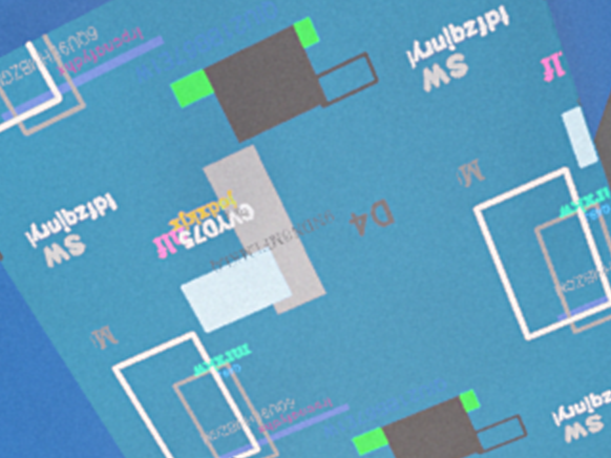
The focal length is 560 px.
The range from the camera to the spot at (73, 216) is 14 cm.
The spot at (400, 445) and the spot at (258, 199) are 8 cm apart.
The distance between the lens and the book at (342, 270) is 15 cm.
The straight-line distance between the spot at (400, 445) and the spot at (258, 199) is 8 cm.
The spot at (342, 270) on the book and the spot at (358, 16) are 6 cm apart.
